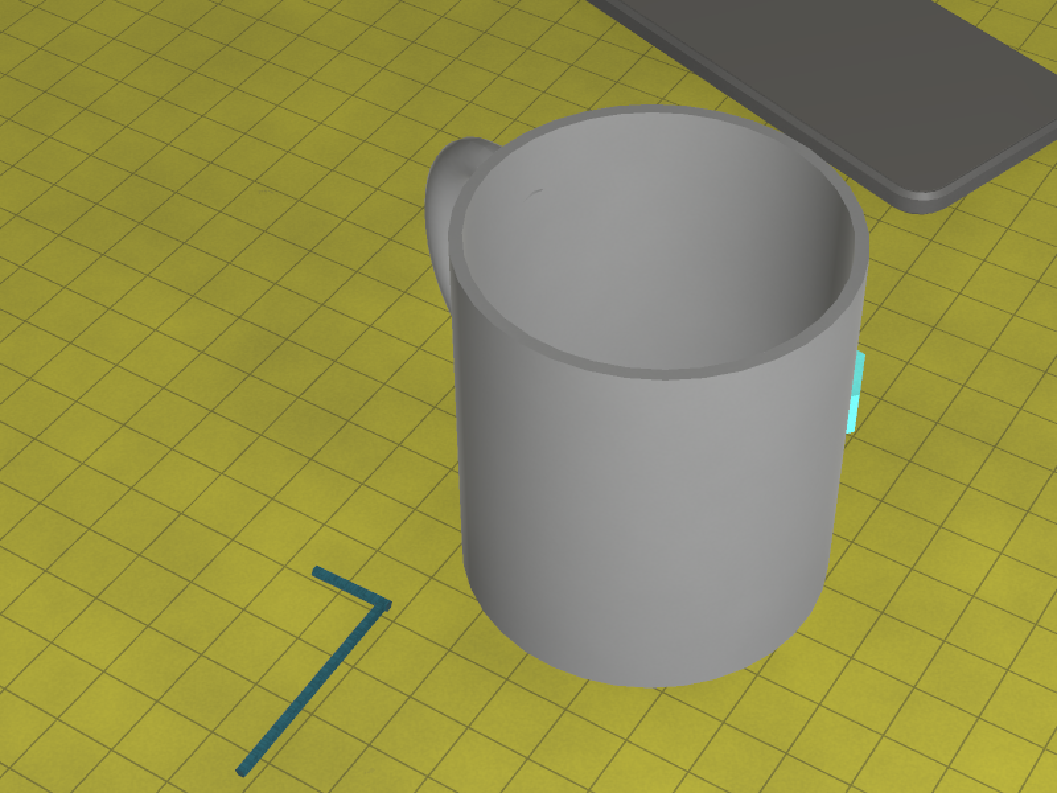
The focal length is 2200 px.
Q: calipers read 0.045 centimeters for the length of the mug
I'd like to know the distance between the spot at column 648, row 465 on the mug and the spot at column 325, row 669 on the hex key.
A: 10.1 centimeters
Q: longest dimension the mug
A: I think there's been a mix-up: it looks like 13.2 centimeters, not 0.045 centimeters.
